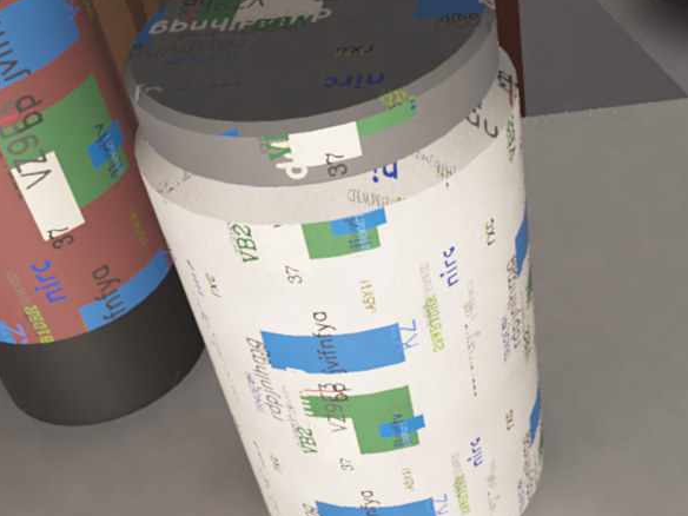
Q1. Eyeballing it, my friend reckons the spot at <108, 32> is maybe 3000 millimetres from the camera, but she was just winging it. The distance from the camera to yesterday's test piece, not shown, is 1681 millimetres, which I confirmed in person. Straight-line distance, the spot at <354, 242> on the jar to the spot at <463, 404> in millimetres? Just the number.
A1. 60

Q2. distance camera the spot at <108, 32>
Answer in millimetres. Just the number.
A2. 3405

